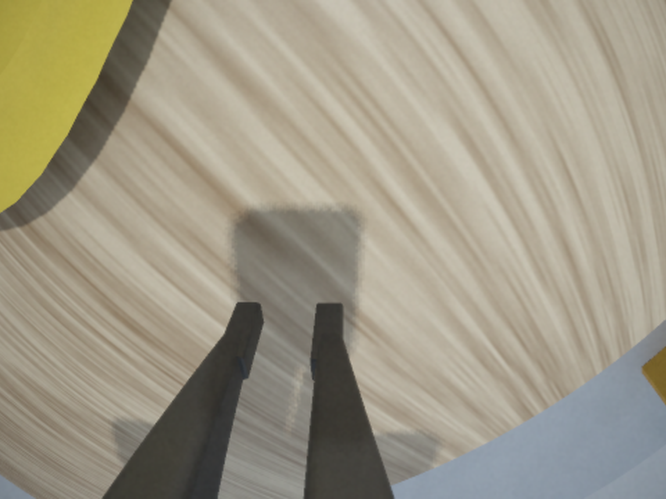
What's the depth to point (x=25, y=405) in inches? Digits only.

6

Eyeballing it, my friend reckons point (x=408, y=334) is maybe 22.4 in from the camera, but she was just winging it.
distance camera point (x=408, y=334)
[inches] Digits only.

4.7

